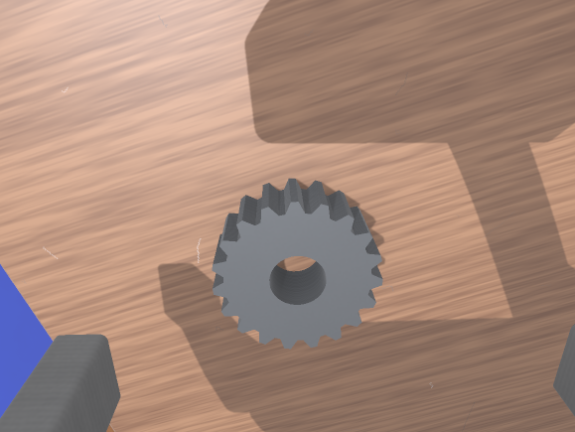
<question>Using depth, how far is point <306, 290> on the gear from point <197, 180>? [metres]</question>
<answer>0.039 meters.</answer>
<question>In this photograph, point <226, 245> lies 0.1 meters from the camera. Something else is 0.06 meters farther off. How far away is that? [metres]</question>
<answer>0.16 meters.</answer>
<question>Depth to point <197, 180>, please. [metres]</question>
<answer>0.11 meters.</answer>
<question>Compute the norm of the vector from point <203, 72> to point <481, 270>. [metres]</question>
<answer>0.09 meters.</answer>
